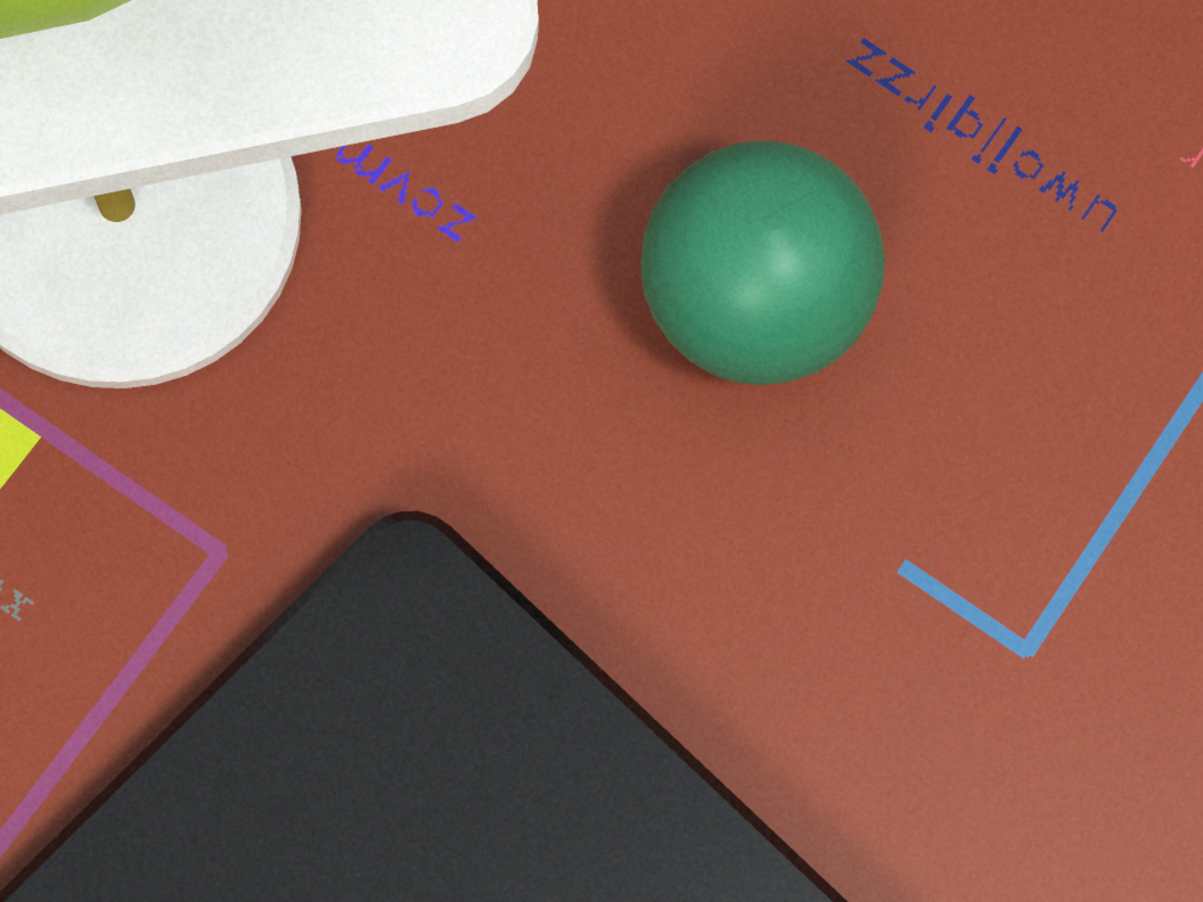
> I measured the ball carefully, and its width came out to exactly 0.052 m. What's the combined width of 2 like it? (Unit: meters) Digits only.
0.104
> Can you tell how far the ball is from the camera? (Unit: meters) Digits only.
0.613
